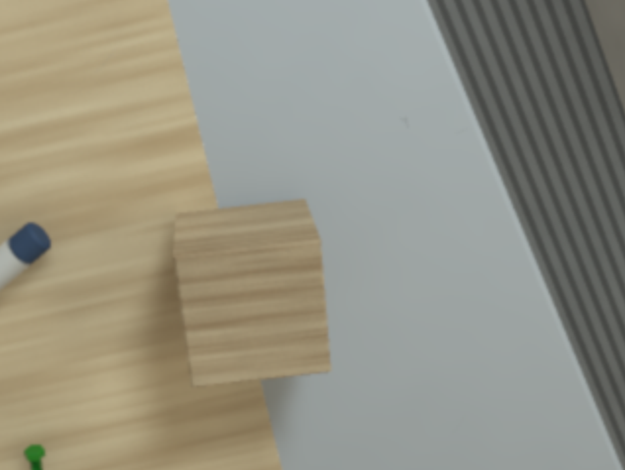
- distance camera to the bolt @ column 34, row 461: 298 mm
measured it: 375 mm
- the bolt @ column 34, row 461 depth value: 375 mm
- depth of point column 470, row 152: 363 mm
